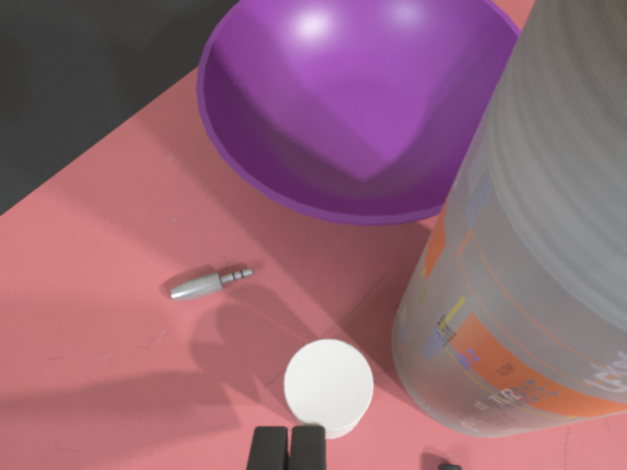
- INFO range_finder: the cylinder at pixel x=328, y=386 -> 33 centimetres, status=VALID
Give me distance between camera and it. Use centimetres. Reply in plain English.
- The depth of the cylinder at pixel x=328, y=386 is 33 centimeters.
